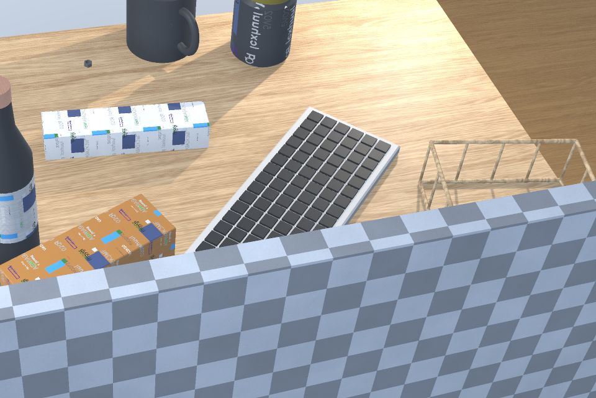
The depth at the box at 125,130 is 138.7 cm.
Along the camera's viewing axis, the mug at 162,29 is 150.9 cm out.
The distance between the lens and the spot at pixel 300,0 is 203.6 cm.
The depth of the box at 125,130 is 138.7 cm.
